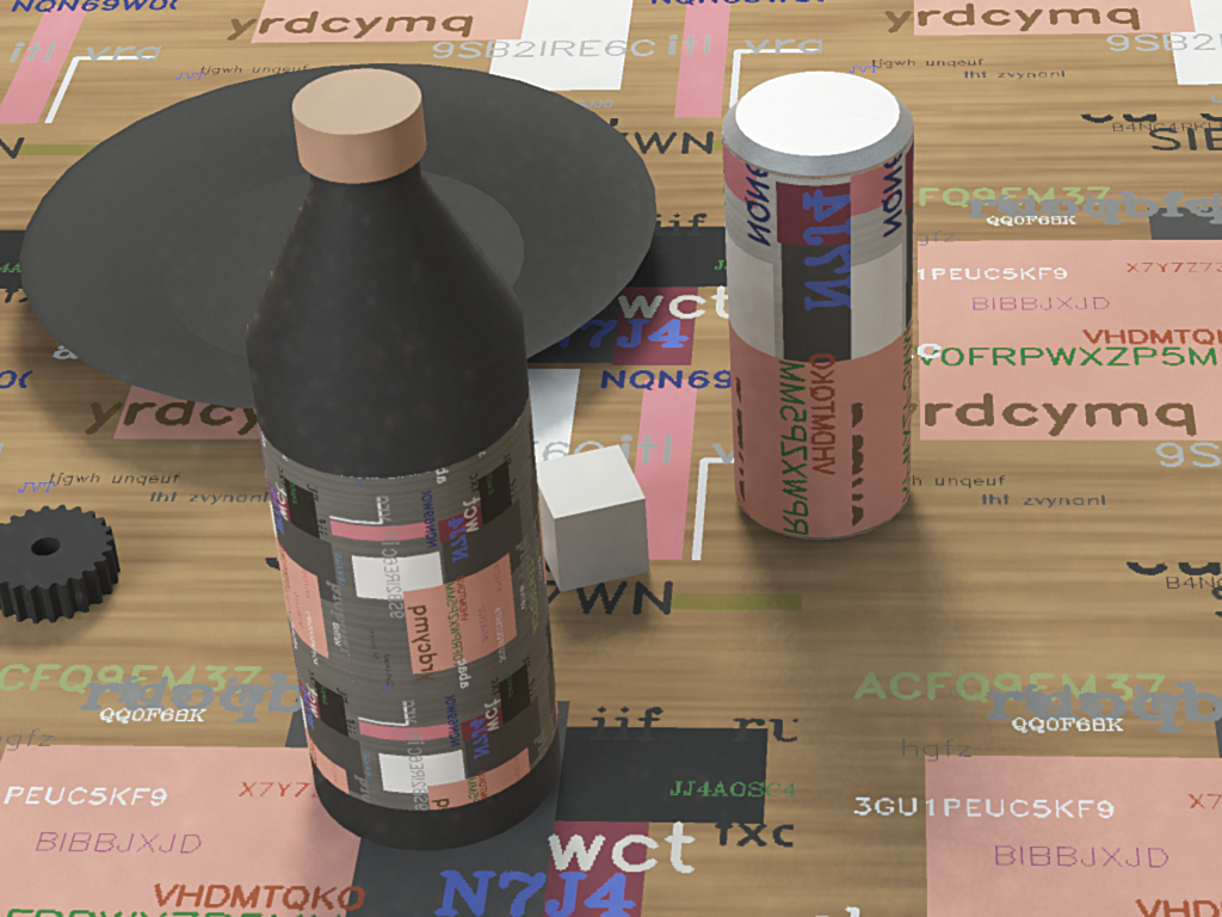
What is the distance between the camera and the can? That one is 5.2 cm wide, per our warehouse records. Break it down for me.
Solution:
True size ~ 5.2 cm, as given
Endpoints: (728, 306), (912, 306)
Size in the image = 912 - 728 = 184 px
Focal length ~ 2940 px
Distance from the camera = focal length * true size / size in the image = 2940 * 5.2 / 184 = 83.1 cm
